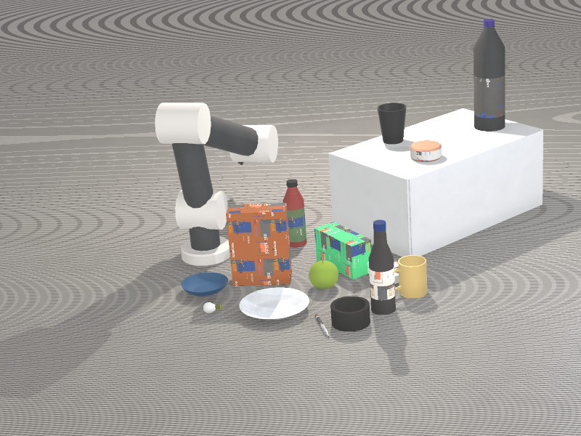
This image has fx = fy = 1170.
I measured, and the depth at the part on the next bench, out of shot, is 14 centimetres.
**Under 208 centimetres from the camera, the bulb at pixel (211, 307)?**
Nope

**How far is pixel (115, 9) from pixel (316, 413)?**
437 centimetres

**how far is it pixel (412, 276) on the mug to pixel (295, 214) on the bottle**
46 centimetres

